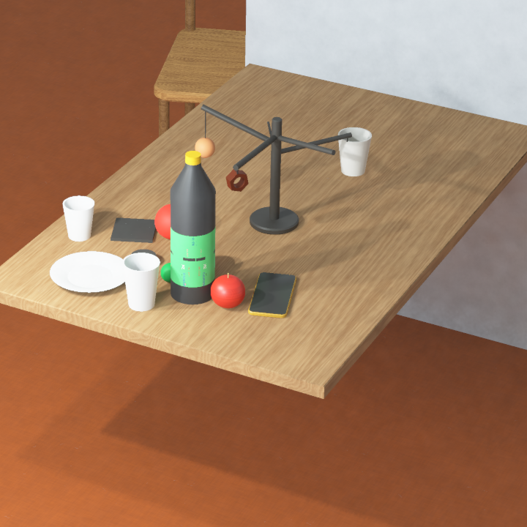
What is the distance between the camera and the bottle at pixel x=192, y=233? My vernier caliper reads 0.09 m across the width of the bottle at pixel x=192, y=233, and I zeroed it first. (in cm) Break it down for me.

True size = 9.0 cm (as stated)
Edges: (170, 227), (214, 227)
Size in the image = 214 − 170 = 44 px
Focal length ≈ 2010 px
Distance = focal length × true size ÷ size in the image = 2010 × 9.0 ÷ 44 = 411.1 cm
